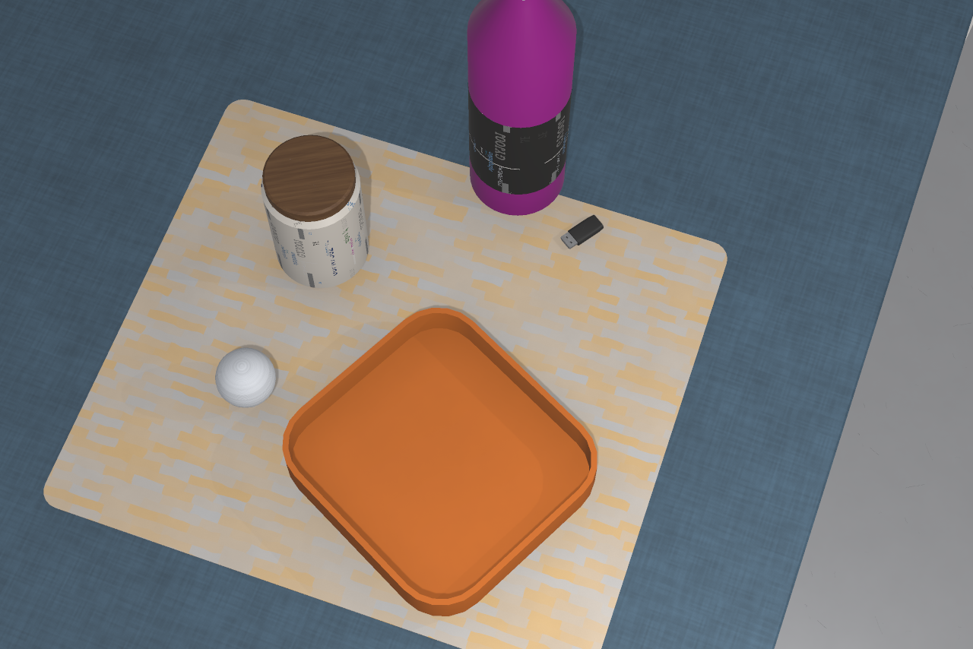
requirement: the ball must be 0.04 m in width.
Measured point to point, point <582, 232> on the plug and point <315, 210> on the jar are 0.27 m apart.
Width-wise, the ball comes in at 0.05 m.
